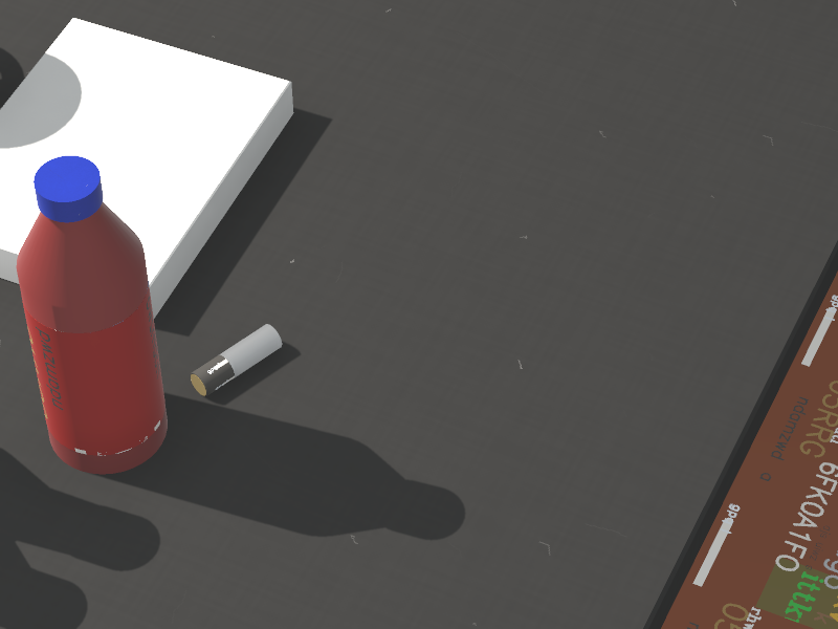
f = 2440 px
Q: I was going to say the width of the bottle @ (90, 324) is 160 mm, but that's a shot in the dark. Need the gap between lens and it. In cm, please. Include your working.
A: Real size ≈ 5.9 cm
Edges: (27, 326), (151, 302)
Apparent size = √((151 - 27)² + (326 - 302)²) = 126 px
Distance from the camera = focal length × real size / apparent size = 2440 × 5.9 / 126 = 114.3 cm
